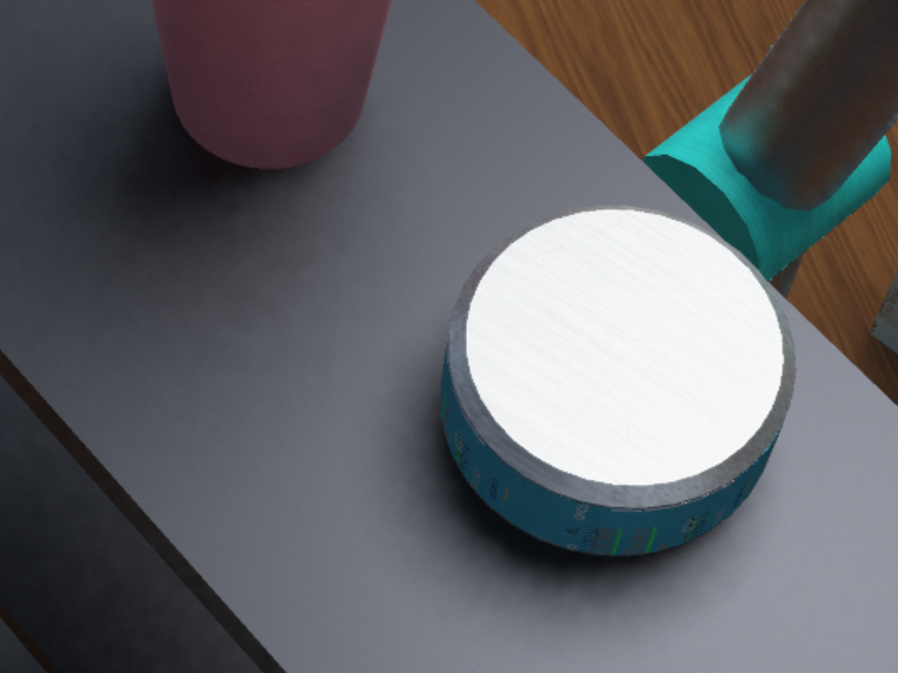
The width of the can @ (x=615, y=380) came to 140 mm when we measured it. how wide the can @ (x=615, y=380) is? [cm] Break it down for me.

True size ≈ 14.0 cm (given)
Answer: 14.0 cm
